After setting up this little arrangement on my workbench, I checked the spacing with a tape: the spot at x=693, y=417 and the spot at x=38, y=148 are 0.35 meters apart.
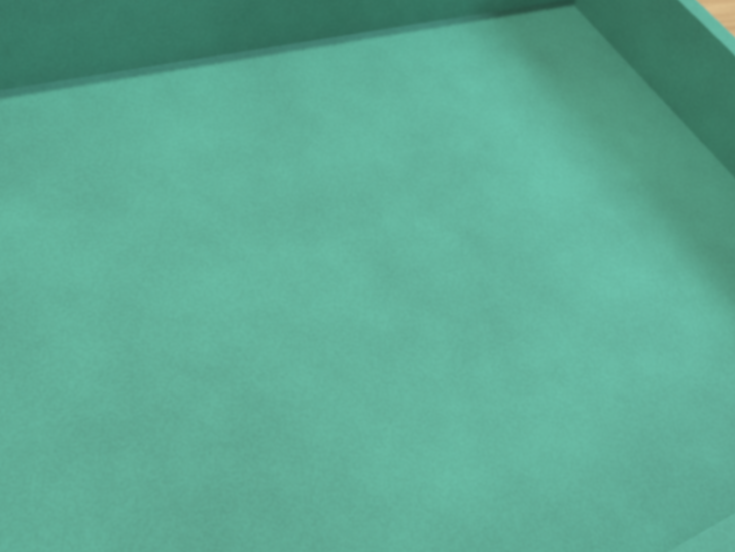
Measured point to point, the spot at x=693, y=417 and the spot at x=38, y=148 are 0.35 meters apart.
